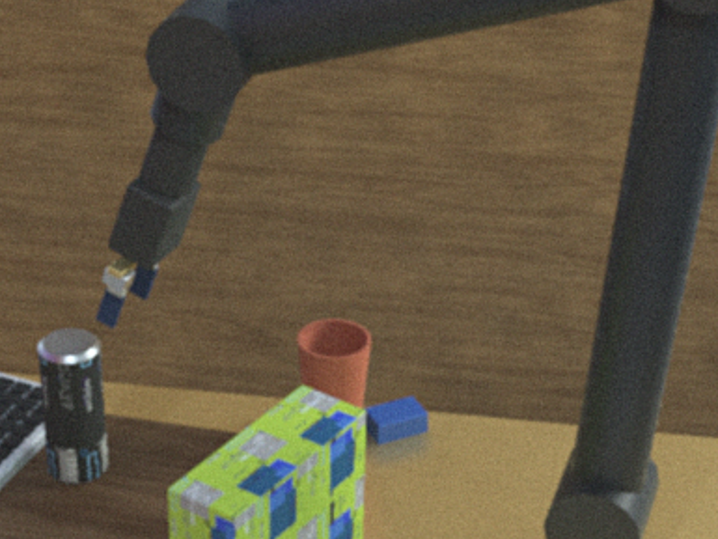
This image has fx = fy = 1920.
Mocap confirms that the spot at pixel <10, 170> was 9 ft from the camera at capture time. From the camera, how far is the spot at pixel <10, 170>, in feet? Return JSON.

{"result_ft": 9}

